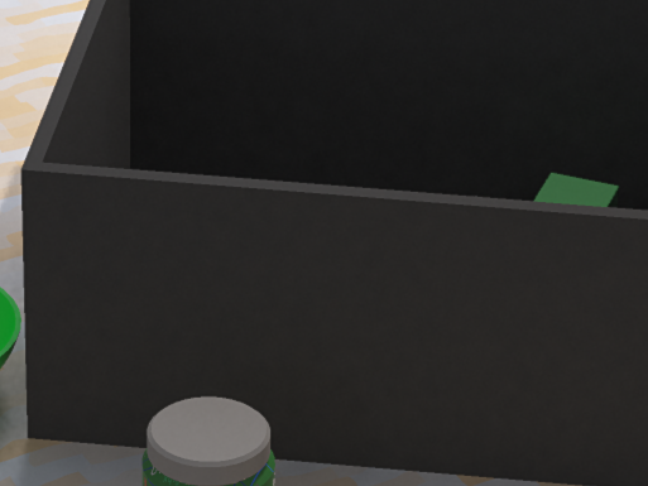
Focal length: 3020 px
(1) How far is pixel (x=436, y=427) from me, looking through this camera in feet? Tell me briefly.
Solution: That's 5.4 ft.
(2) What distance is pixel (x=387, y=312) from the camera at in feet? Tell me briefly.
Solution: Depth: 5.3 ft.
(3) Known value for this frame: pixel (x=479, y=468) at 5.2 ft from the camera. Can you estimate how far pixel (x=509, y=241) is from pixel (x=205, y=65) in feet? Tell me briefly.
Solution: Straight line: 1.1 ft.
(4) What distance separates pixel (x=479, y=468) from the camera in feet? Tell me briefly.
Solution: That's 5.2 ft.
